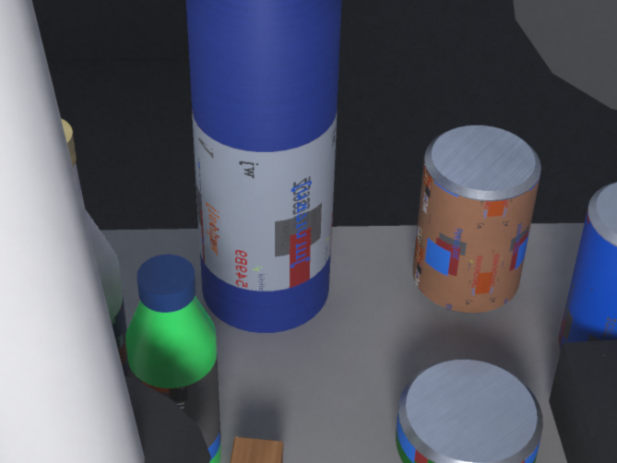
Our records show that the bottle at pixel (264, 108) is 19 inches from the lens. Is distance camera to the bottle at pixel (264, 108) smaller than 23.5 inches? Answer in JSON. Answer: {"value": true}
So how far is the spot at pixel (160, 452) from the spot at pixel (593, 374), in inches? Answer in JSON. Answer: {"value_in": 7.9}
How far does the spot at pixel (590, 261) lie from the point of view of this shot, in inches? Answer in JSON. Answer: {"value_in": 20.4}
